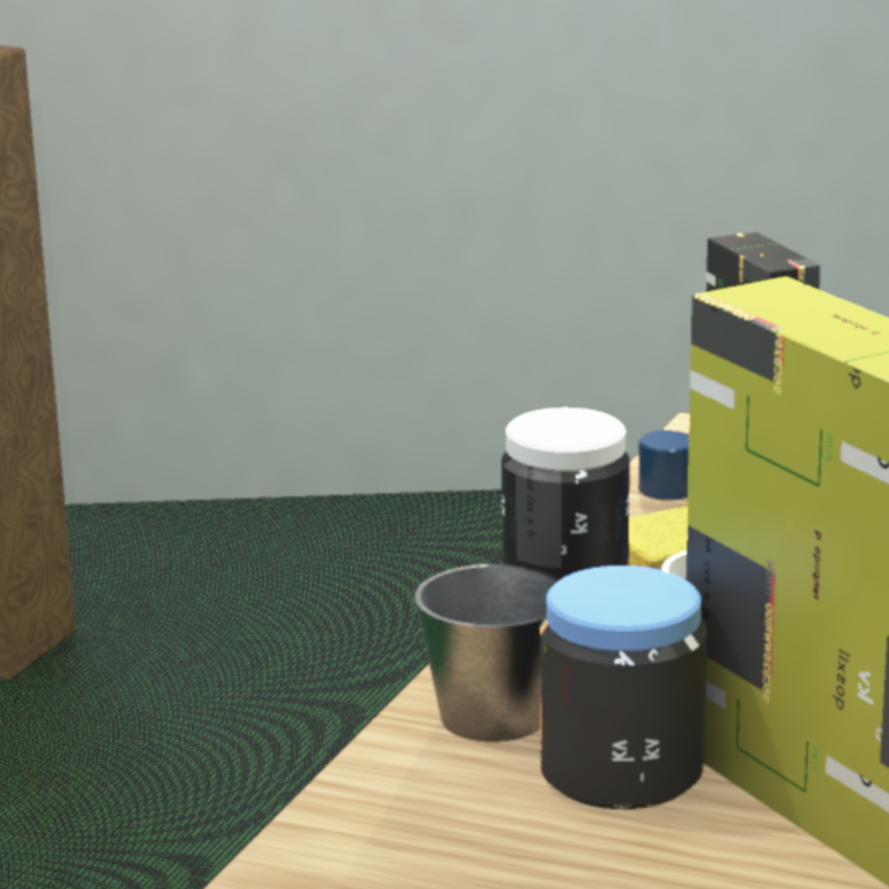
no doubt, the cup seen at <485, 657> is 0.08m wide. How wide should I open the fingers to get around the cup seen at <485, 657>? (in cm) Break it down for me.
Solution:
Actual size = 8.0 cm (your figure)
No estimate is needed, so the answer is 8.0 cm.
